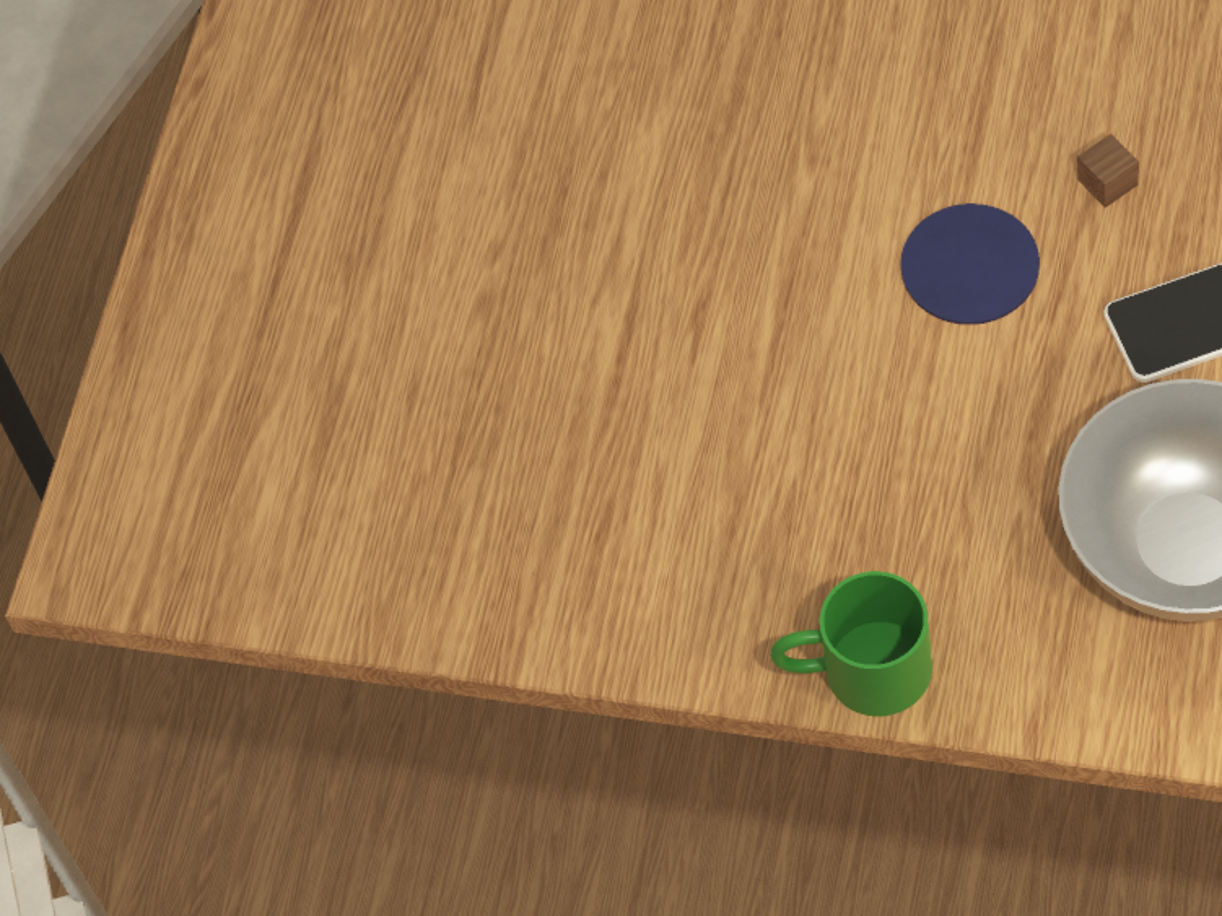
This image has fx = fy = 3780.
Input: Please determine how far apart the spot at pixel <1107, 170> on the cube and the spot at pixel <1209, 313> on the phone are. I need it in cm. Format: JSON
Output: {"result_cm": 13}
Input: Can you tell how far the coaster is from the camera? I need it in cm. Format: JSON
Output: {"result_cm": 280}
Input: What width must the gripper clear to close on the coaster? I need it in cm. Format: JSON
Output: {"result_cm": 10}
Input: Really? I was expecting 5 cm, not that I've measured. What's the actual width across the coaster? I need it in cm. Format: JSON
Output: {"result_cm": 10}
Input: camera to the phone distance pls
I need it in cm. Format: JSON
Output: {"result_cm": 278}
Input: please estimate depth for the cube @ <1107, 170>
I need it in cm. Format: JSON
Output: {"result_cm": 281}
